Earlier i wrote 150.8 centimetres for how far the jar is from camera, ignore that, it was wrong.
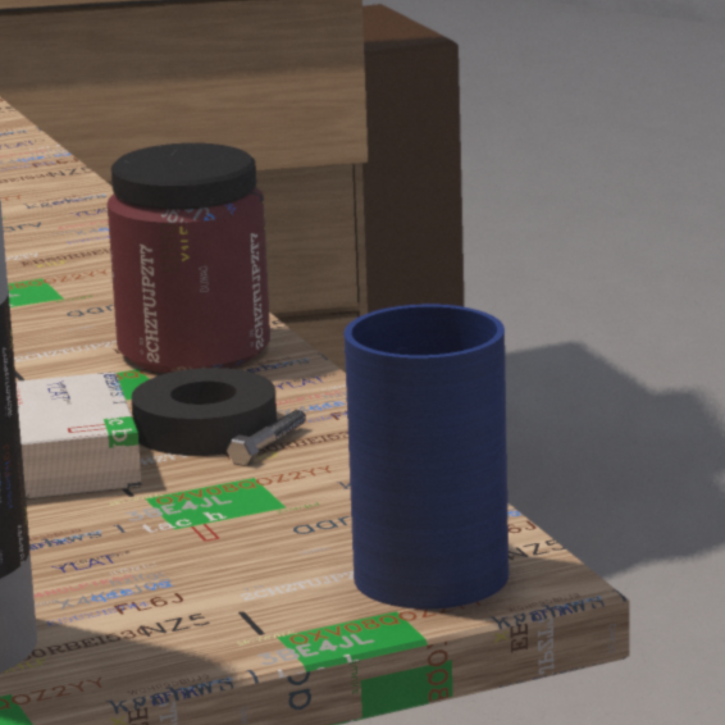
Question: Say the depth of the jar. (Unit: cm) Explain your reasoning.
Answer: Actual size ≈ 11.7 cm
Opposite edges: (181, 144), (196, 368)
Apparent size = sqrt((196 - 181)^2 + (368 - 144)^2) = 225 px
Focal length ≈ 2910 px
Depth = focal length * actual size / apparent size = 2910 * 11.7 / 225 = 151.3 cm
